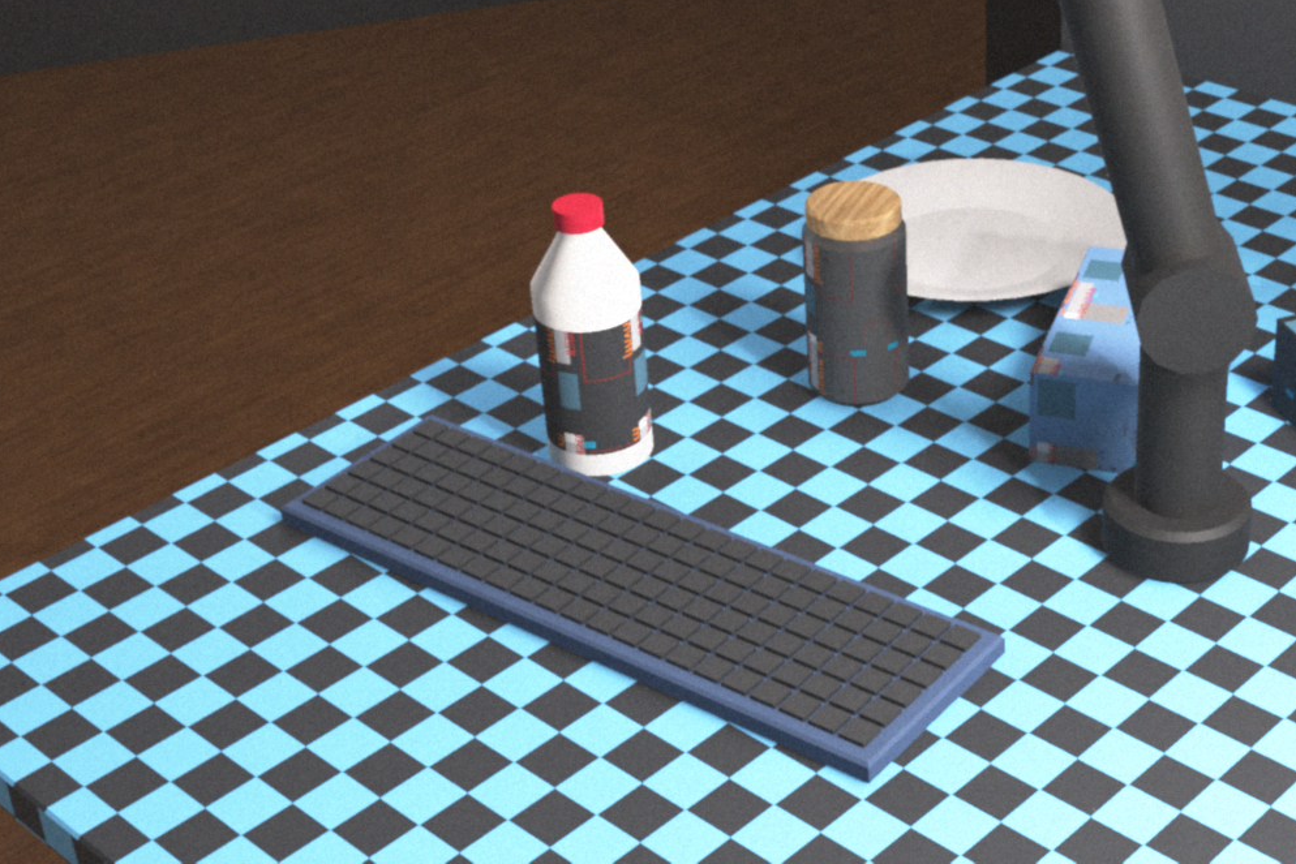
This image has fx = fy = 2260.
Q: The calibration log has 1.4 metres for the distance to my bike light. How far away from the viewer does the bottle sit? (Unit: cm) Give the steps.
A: True size ≈ 6.5 cm
Edge pixels: (536, 340), (642, 328)
Size in pixels = √((642 - 536)² + (340 - 328)²) = 107 px
Distance from the camera = focal length · true size / size in pixels = 2260 · 6.5 / 107 = 137.3 cm
